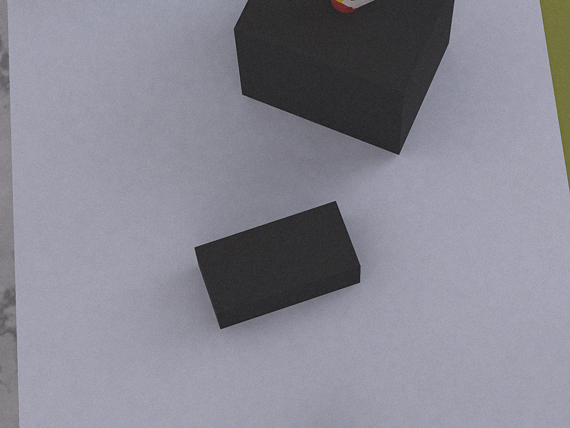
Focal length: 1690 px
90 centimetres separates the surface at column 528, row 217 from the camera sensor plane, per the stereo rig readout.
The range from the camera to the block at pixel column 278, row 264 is 86.7 centimetres.
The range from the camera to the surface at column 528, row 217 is 90 centimetres.
